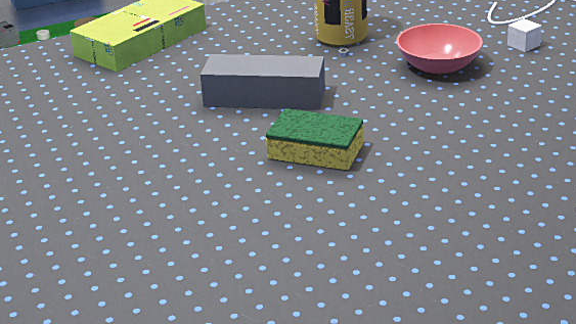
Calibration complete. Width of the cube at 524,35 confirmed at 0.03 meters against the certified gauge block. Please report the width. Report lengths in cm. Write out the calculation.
Actual size ≈ 3.0 cm (your figure)
No estimate is needed, so the answer is 3.0 cm.
